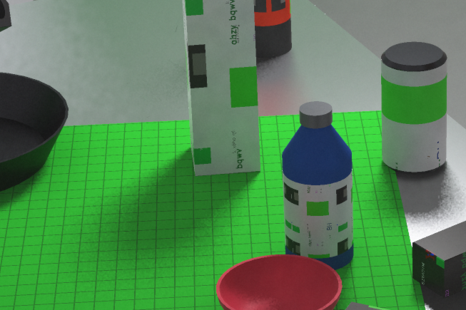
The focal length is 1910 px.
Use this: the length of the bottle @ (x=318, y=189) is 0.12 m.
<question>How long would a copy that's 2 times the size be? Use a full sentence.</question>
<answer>Going by the figure you gave, it's 0.24 m.</answer>
